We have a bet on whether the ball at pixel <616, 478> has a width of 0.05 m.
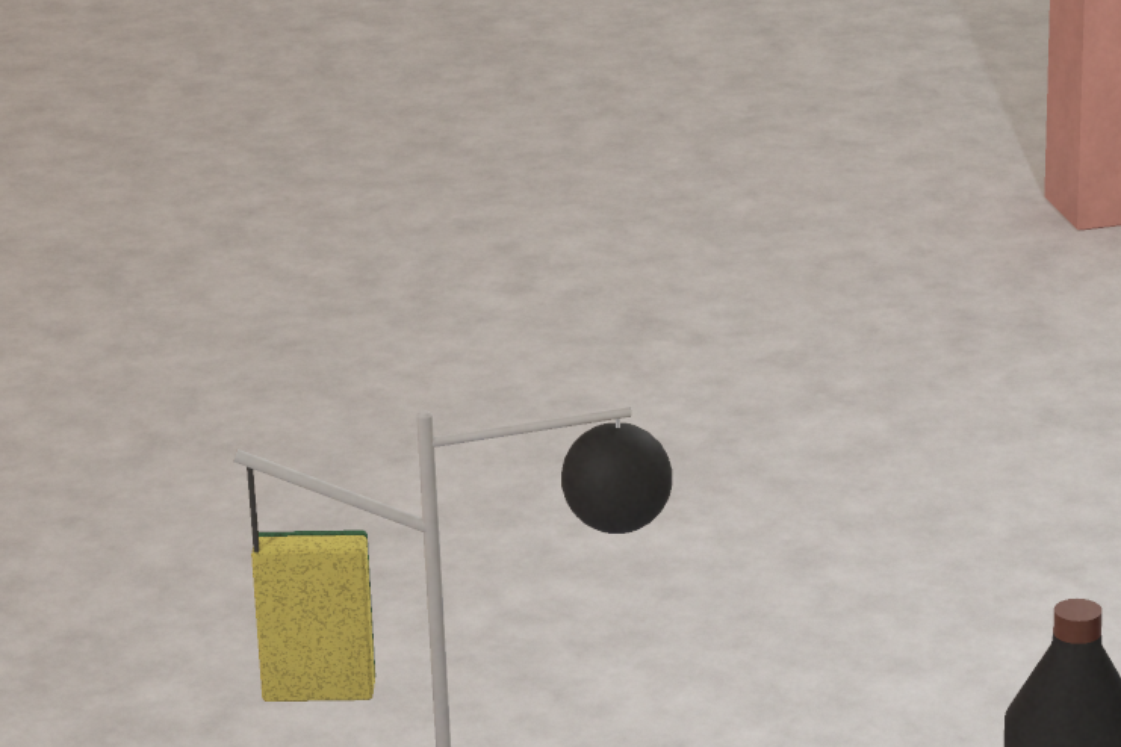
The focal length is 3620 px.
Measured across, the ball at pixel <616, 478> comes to 0.07 m.
